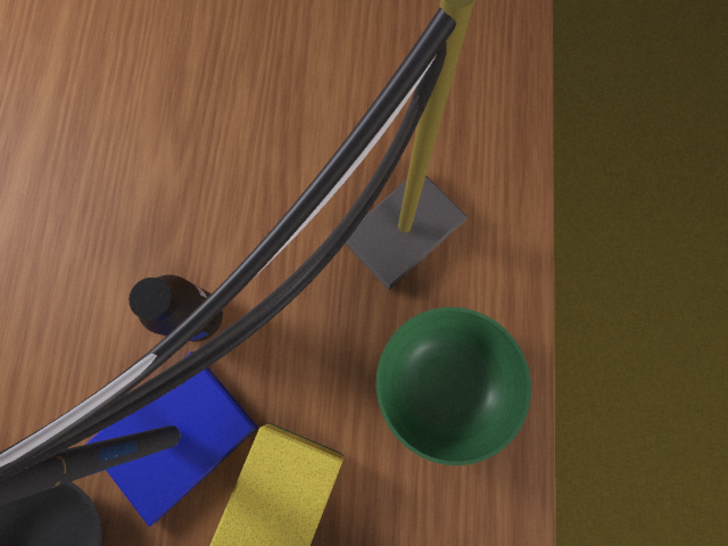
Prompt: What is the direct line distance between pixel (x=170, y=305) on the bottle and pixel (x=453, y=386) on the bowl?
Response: Roughly 0.24 m.

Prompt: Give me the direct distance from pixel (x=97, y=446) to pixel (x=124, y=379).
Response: Roughly 0.093 m.

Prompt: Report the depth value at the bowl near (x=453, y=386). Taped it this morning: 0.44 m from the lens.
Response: 0.44 m.

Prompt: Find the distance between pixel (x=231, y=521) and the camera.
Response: Roughly 0.392 m.

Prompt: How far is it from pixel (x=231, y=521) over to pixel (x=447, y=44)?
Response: Roughly 0.369 m.

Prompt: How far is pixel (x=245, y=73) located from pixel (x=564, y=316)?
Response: Roughly 1.038 m.

